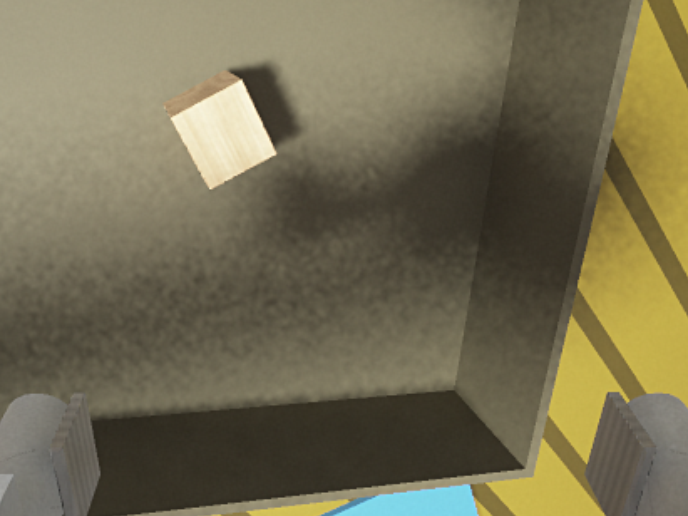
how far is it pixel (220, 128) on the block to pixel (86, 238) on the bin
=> 3.2 in
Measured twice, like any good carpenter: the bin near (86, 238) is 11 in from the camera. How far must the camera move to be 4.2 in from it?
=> 6.8 in
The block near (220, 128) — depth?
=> 9.7 in
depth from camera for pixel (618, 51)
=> 9.9 in
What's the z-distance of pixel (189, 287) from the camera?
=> 11.9 in
